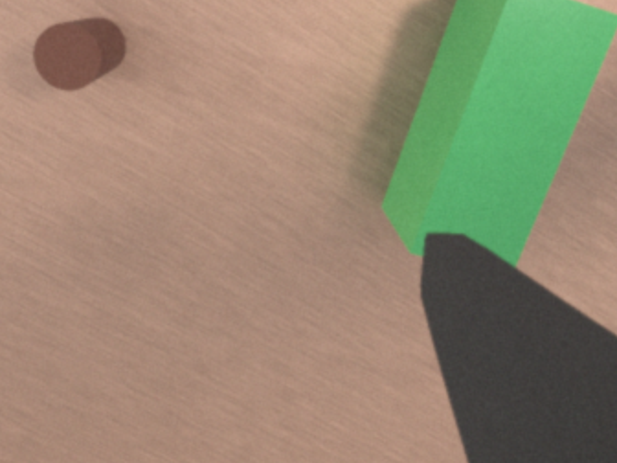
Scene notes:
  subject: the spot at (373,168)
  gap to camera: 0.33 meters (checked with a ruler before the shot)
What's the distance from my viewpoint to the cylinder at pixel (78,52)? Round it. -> 0.25 meters.
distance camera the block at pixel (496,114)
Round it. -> 0.26 meters.
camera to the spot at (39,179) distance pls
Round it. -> 0.32 meters.
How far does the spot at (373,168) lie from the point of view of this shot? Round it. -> 0.33 meters from the camera.
